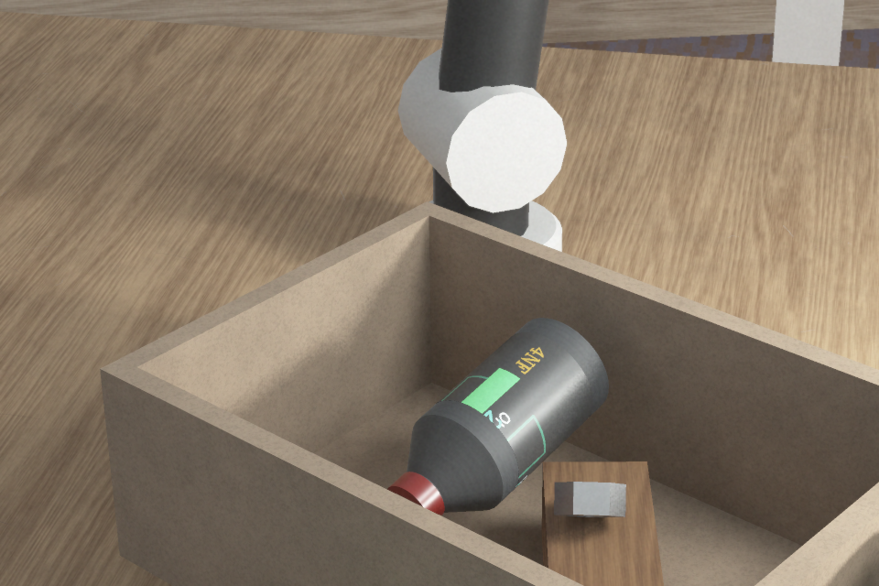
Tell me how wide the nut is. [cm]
1.7
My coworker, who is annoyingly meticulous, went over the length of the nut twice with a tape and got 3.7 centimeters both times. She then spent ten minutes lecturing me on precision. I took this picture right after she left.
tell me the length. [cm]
3.7
